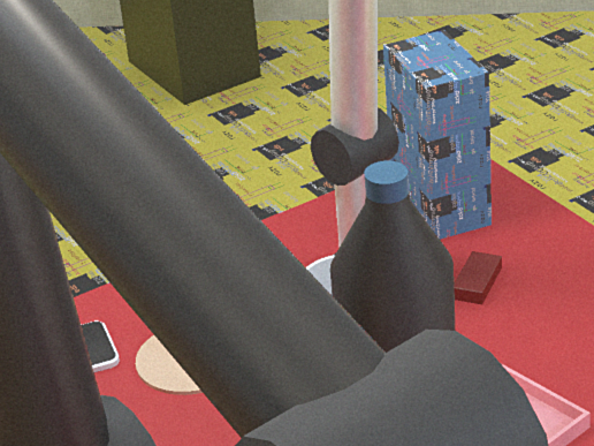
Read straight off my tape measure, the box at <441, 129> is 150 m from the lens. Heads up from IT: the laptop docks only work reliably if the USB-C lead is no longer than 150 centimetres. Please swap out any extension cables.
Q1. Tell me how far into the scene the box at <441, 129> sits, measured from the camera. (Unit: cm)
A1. That 150 m doesn't fit this picture. I'd estimate 153.5 centimetres.

